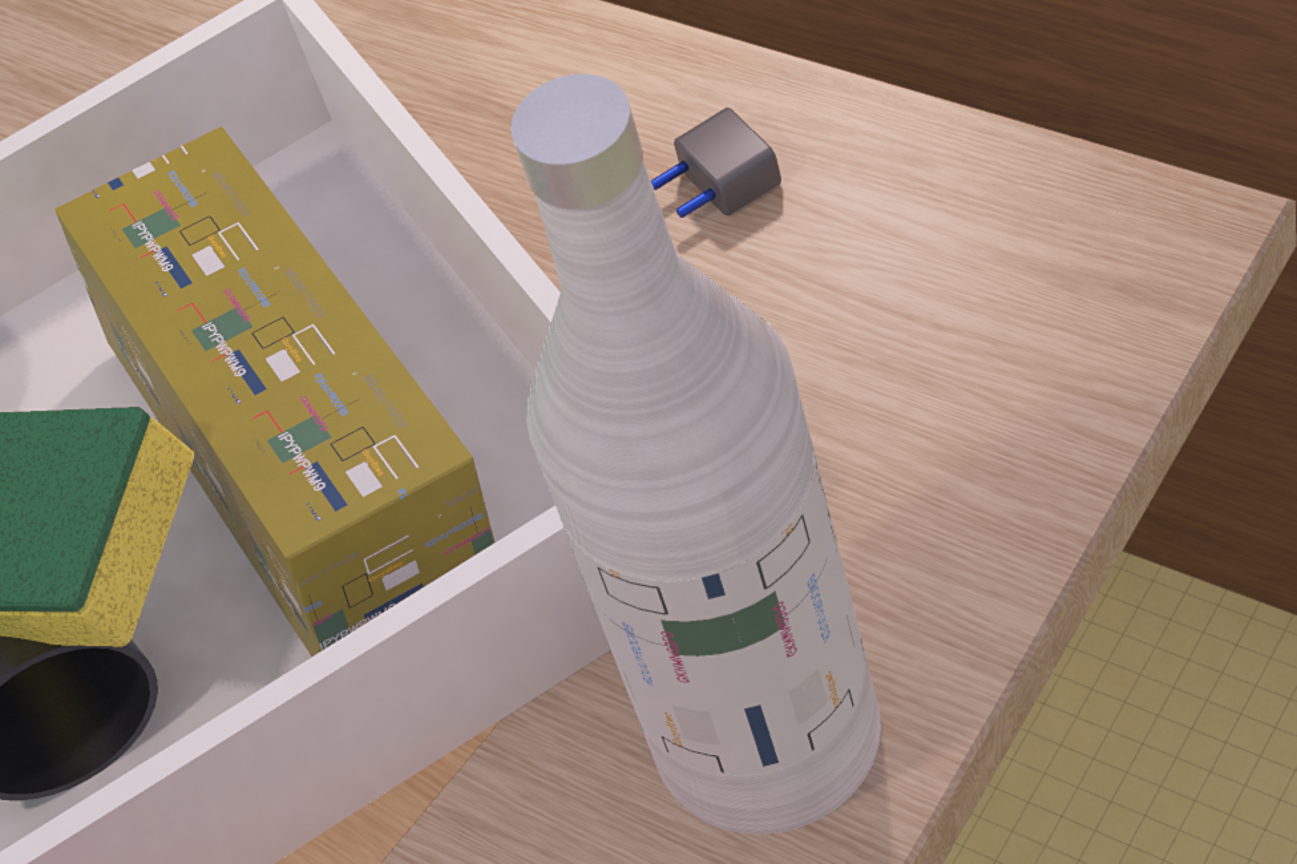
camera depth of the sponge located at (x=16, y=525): 88.6 cm.
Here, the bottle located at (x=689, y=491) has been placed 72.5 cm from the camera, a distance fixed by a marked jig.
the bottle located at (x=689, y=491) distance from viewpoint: 72.5 cm.
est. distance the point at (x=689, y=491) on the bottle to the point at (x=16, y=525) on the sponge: 26.4 cm.
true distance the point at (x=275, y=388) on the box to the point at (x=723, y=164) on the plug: 20.8 cm.
